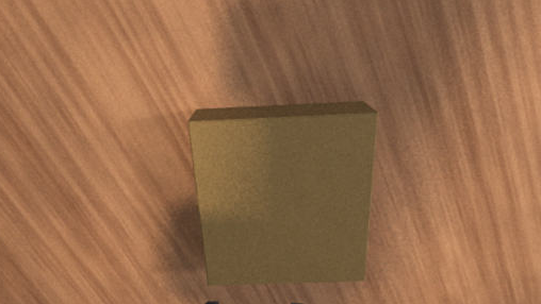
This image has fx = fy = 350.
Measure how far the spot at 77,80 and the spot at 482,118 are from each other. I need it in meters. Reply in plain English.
Around 0.199 meters.
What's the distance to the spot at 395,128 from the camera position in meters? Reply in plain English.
0.177 meters from the camera.
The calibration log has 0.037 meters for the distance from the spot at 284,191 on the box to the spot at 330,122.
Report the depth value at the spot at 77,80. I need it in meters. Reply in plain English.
It's 0.16 meters away.
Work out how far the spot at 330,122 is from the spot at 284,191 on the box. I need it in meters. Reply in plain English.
Straight line: 0.037 meters.
